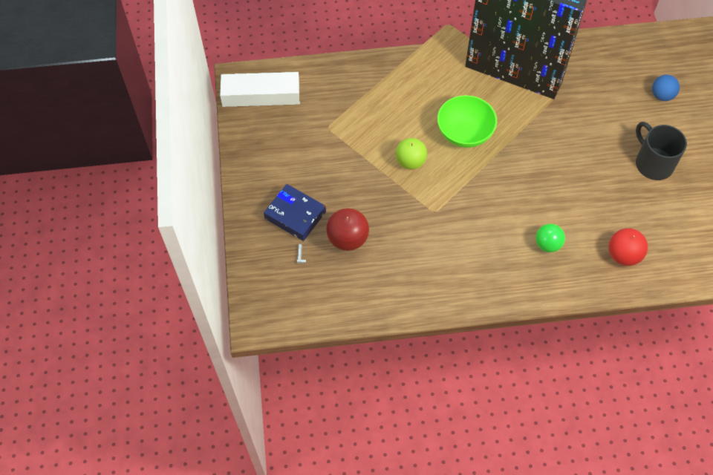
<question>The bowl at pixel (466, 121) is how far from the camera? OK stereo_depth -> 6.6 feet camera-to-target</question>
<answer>It's 6.6 feet, as stated.</answer>
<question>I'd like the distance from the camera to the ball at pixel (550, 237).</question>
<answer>6 feet.</answer>
